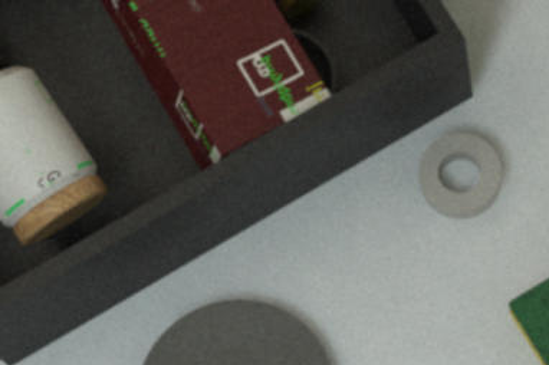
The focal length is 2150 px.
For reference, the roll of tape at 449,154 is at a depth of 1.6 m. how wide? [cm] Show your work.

Depth = 160.0 cm (as stated)
Opposite edges: (418, 176), (500, 176)
Size in pixels = 500 − 418 = 82 px
Real size = depth × size in pixels ÷ focal length = 160.0 × 82 ÷ 2150 = 6.1 cm
